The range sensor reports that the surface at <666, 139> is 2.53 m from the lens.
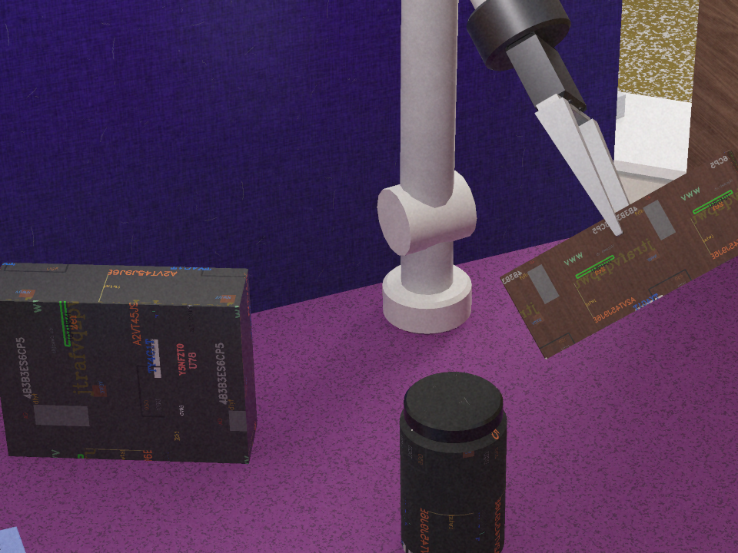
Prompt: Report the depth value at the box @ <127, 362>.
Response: 1.66 m.

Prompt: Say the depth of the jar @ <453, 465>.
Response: 1.53 m from the camera.

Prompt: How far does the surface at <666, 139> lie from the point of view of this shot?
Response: Based on your figure, 2.53 m.

